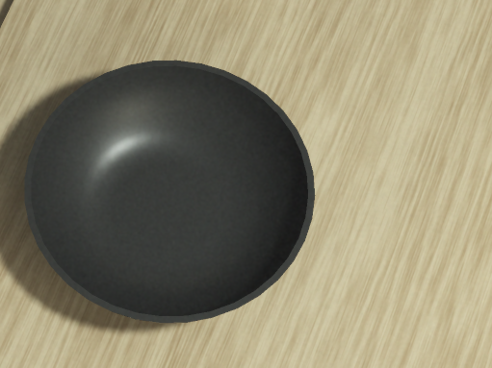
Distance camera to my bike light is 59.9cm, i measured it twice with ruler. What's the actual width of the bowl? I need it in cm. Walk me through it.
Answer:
Distance from the camera ≈ 89.4 cm
Edges: (24, 192), (314, 192)
Apparent size = 314 − 24 = 290 px
Focal length ≈ 2030 px
Real size = distance from the camera × apparent size / focal length = 89.4 × 290 / 2030 = 12.8 cm
